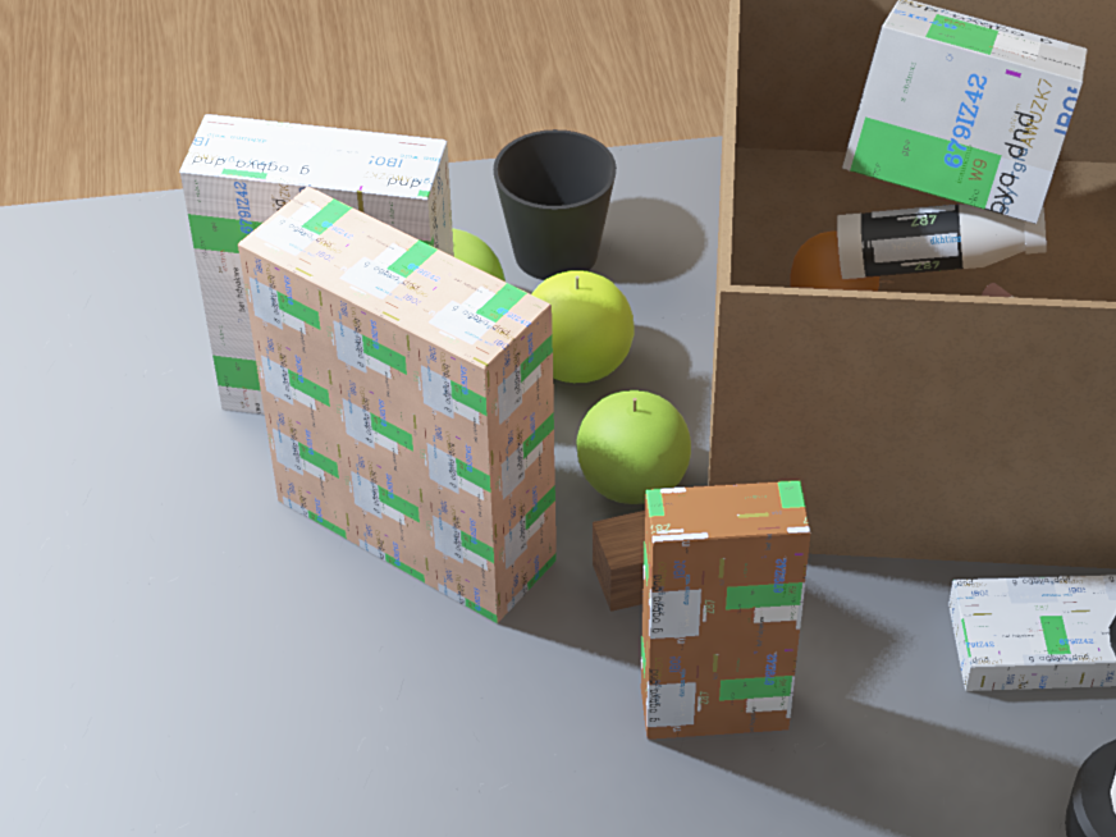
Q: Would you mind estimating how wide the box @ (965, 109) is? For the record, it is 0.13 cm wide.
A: About 0.13 meters, going by the photo. Is 0.13 cm a typo?
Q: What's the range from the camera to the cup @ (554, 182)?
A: 1.59 meters
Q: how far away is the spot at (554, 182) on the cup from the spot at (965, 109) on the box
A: 0.32 meters
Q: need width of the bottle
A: 0.04 meters
